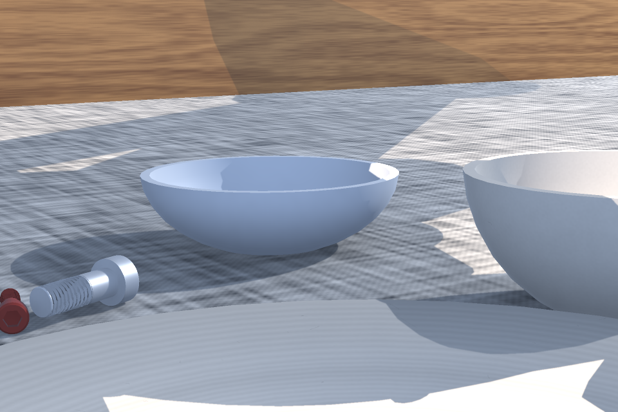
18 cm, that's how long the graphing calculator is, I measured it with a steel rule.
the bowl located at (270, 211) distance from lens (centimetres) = 31.1
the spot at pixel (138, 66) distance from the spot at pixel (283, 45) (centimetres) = 15.5
